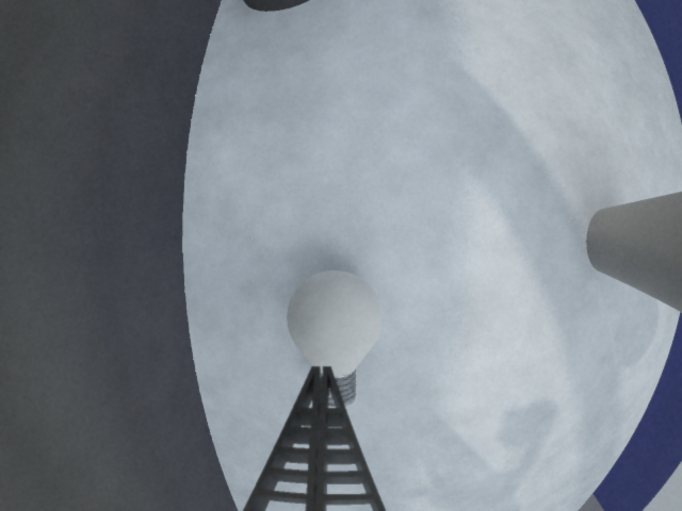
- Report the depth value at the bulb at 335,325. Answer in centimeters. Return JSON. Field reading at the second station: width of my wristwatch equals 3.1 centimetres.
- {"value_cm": 13.3}
